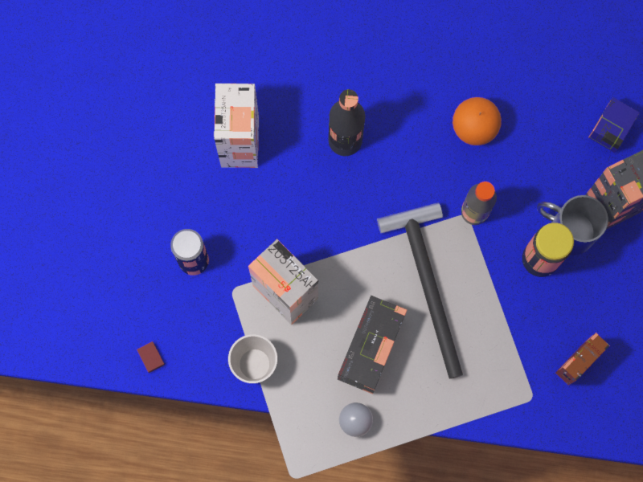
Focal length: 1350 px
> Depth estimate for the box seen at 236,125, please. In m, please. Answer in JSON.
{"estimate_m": 2.21}
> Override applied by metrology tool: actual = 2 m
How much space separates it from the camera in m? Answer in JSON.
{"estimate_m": 2}
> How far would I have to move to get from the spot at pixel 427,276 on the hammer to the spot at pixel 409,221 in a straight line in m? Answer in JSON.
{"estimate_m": 0.09}
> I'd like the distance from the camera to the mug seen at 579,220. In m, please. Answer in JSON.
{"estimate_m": 2.13}
